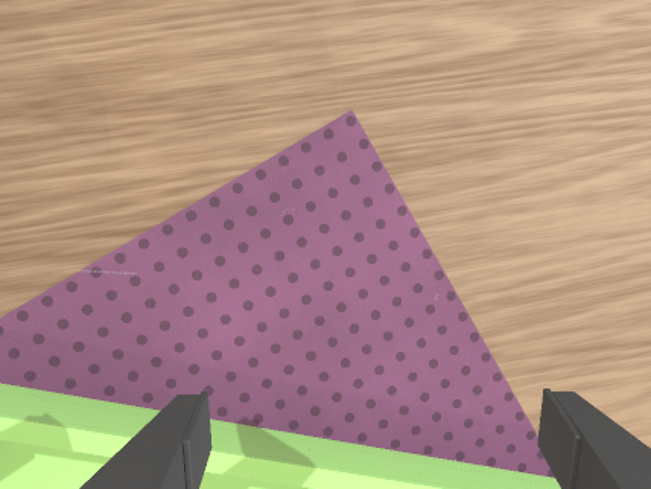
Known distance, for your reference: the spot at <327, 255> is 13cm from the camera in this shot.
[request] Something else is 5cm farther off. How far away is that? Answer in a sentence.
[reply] It works out to 18cm.
